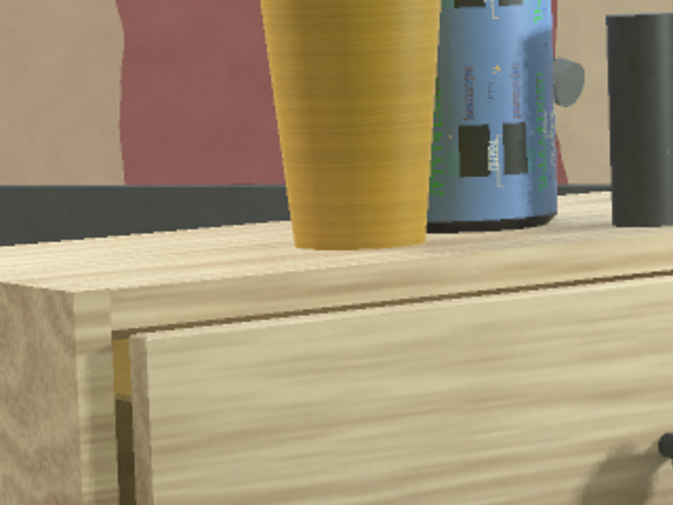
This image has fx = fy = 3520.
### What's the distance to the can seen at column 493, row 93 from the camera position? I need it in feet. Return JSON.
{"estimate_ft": 4.5}

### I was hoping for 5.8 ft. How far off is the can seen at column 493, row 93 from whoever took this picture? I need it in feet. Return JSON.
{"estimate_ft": 4.5}

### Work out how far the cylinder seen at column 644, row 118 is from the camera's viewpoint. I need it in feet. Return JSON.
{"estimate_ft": 4.5}

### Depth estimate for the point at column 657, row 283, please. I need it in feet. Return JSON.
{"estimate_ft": 4.4}

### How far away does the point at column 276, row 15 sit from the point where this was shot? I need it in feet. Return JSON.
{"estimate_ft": 4.4}

